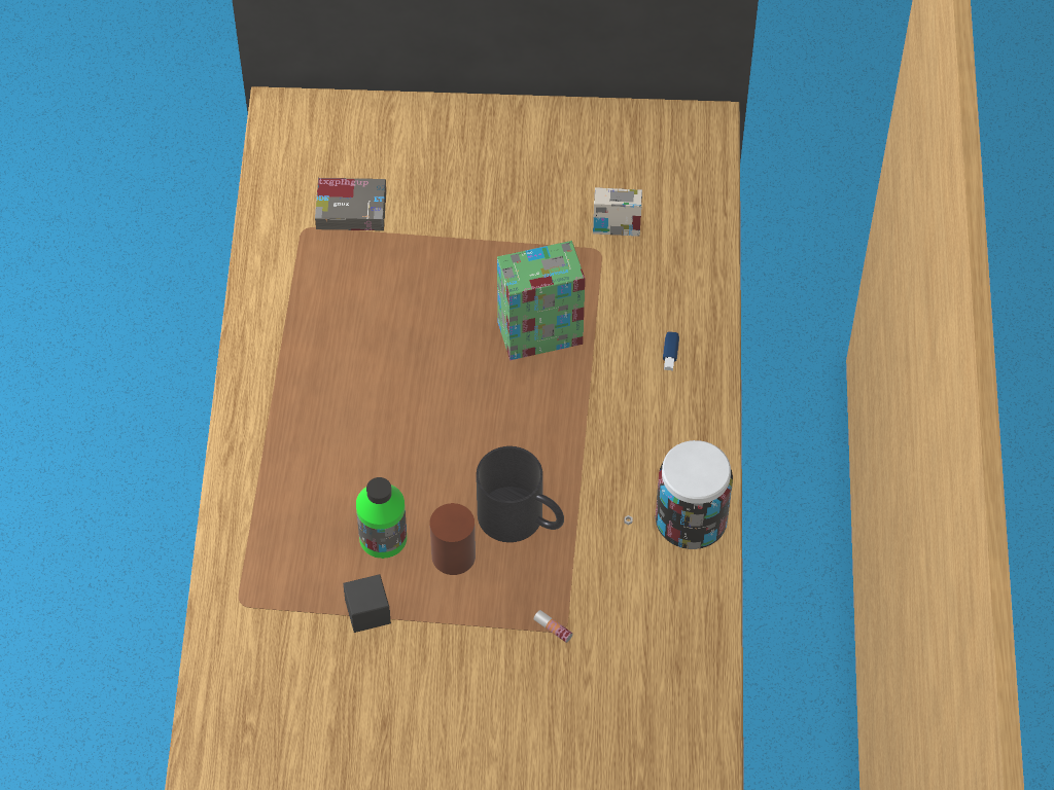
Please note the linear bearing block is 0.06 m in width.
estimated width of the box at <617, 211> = 0.06 m
